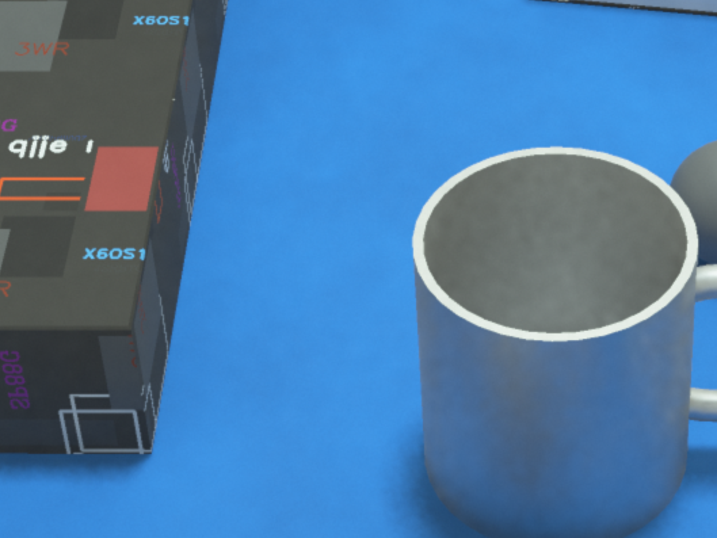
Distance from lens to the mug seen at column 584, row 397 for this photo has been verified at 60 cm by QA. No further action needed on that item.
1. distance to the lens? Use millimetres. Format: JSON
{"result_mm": 600}
